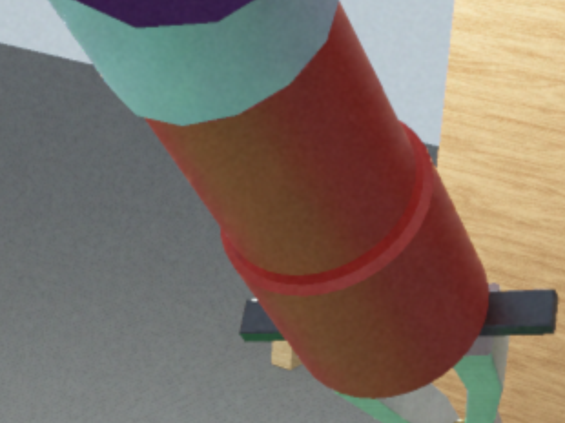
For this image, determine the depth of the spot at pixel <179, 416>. 3219 mm, roughly.
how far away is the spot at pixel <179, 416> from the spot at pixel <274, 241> About 2854 mm.
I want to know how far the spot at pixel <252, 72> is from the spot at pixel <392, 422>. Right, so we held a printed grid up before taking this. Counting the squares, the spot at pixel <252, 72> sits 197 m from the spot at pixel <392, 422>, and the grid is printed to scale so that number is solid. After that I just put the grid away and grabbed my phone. About 197 mm, going by the photo. Is 197 m a typo?
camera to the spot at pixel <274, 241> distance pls The camera is 401 mm from the spot at pixel <274, 241>.
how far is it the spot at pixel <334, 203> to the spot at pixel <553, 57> Looks like 1688 mm.
